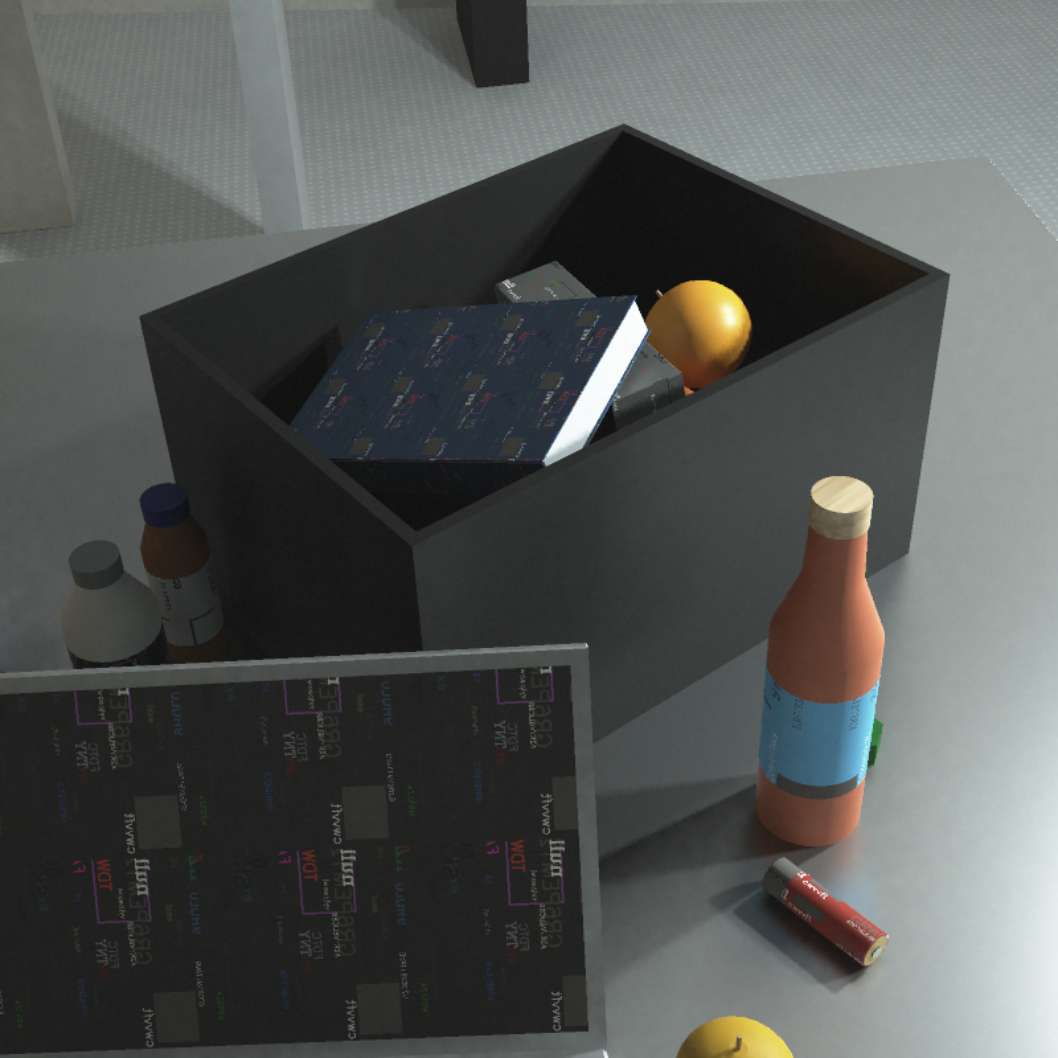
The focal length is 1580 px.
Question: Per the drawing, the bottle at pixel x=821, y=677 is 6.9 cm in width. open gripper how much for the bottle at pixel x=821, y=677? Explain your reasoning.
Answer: Physical size = 6.9 cm (given)
There's nothing to calculate: the width is 6.9 cm.
